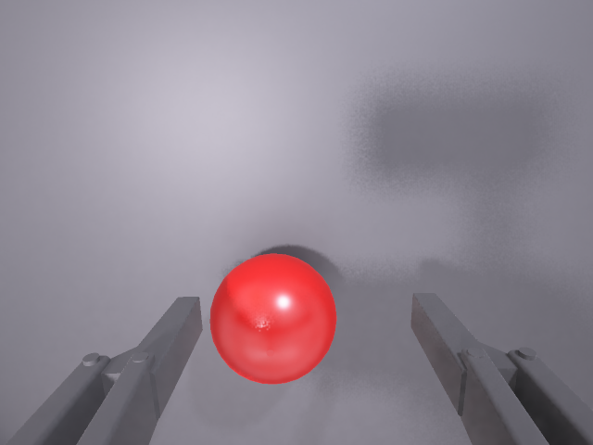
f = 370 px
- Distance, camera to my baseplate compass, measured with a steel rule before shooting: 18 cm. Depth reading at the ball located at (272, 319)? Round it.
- 17 cm
